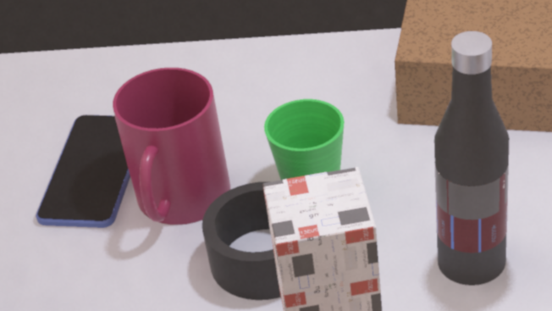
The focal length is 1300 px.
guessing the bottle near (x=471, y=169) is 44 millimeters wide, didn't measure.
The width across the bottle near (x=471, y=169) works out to 58 millimeters.
